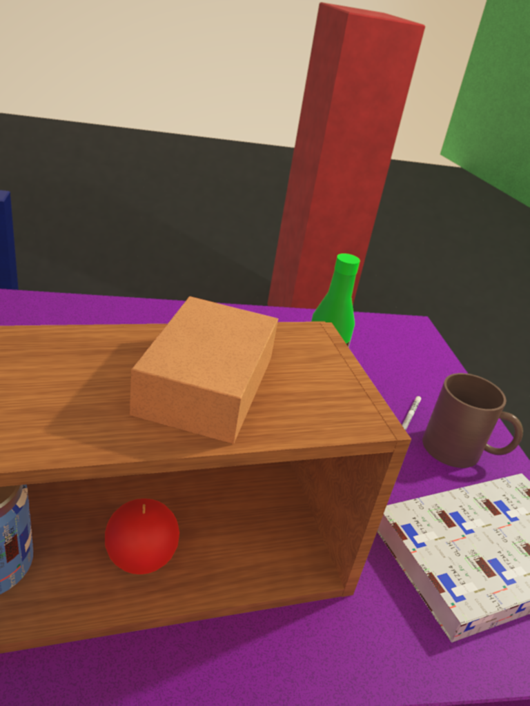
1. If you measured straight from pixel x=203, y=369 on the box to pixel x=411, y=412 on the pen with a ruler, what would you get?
0.513 metres.
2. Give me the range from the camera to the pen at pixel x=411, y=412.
0.898 metres.
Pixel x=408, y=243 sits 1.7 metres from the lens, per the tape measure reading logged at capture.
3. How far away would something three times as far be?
5.1 metres.
